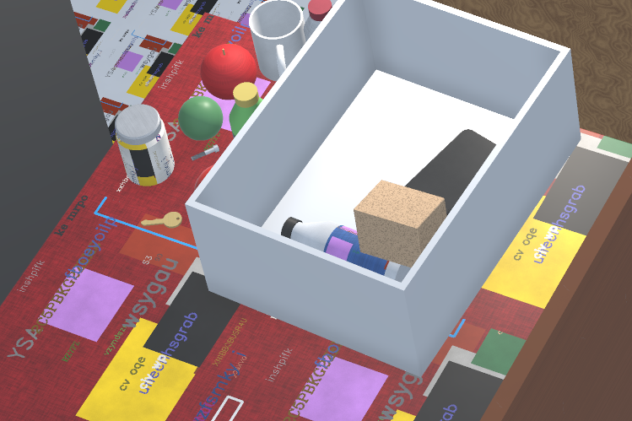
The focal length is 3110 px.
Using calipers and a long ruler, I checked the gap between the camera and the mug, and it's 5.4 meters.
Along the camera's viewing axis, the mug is 5.4 meters out.
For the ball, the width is 0.07 meters.
